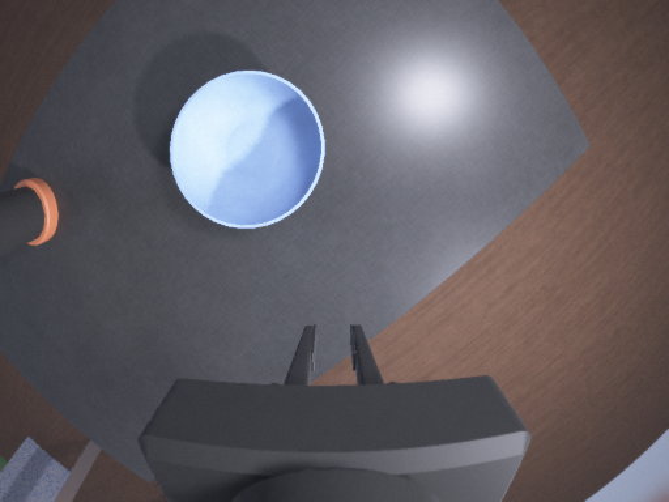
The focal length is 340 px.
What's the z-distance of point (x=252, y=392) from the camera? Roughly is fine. 3 inches
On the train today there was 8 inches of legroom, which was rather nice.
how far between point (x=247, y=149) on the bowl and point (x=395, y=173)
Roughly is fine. 6 inches
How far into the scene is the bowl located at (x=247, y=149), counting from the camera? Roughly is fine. 13 inches
